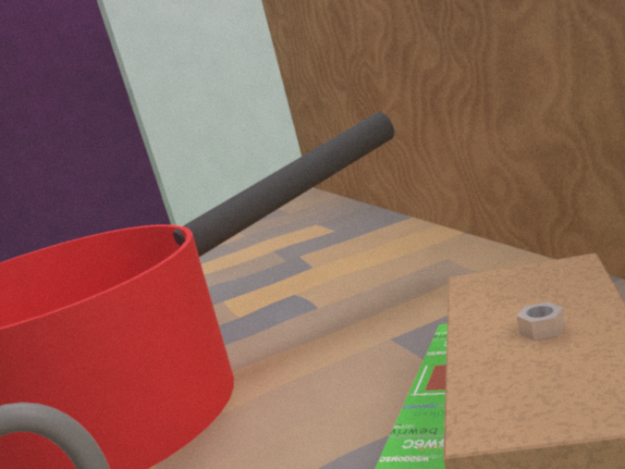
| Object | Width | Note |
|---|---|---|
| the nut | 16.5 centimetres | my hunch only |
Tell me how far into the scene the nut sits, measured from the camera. 27.1 centimetres.
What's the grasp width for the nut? 1.8 centimetres.
